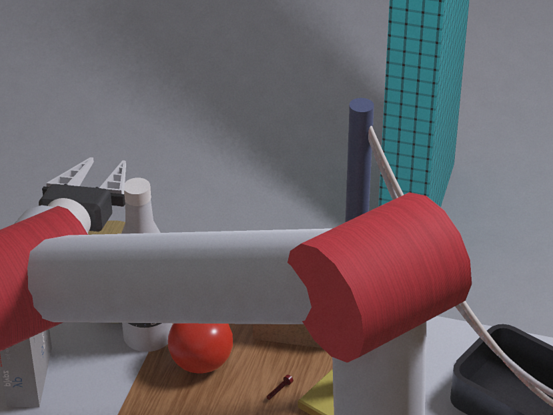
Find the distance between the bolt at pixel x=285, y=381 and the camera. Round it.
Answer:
About 69 inches
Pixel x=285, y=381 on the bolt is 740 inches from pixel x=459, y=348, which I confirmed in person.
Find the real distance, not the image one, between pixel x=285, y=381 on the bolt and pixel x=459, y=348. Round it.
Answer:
That 740 inches doesn't fit this picture. I'd estimate 9 inches.
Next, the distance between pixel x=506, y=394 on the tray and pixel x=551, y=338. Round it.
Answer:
About 5 inches
